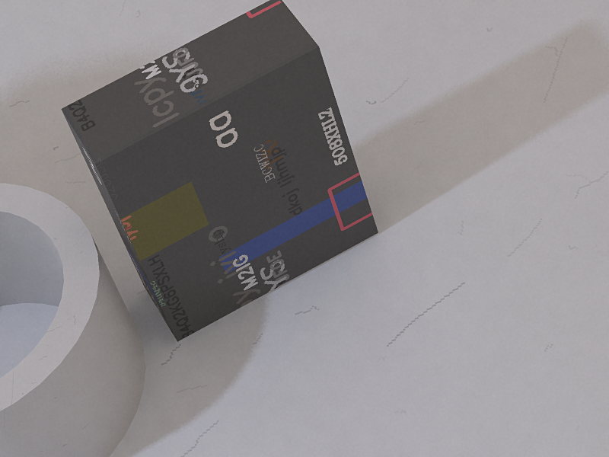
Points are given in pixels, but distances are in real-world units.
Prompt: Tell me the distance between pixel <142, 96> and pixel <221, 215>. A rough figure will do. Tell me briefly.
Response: Close to 2 inches.

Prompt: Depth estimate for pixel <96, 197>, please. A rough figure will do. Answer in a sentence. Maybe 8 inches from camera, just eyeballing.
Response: That's 27 inches.

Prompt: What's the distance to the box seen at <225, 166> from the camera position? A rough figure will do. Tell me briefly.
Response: Maybe 24 inches.

